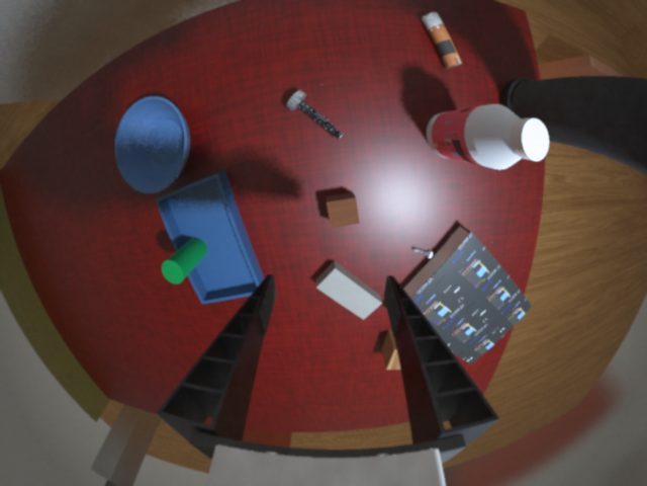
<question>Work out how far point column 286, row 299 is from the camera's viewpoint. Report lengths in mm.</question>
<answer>Measured from the camera, point column 286, row 299 is 348 mm away.</answer>
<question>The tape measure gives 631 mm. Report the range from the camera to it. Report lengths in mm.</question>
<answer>The depth of point column 286, row 299 is 631 mm.</answer>
